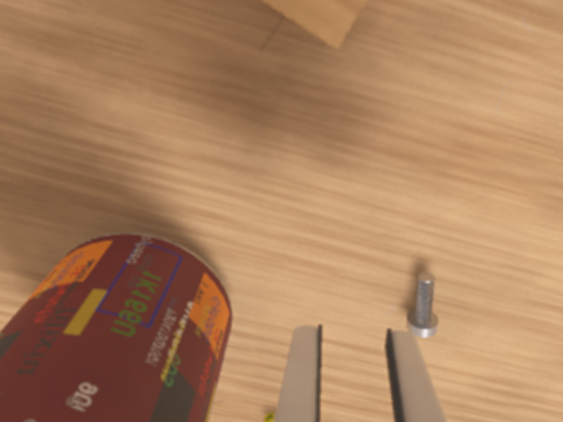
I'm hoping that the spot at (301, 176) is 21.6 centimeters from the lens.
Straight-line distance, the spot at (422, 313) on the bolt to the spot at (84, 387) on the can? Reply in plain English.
Straight-line distance, the spot at (422, 313) on the bolt to the spot at (84, 387) on the can: 10.9 centimeters.
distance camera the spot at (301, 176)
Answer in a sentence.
The distance from the camera to the spot at (301, 176) is 15.8 centimeters.
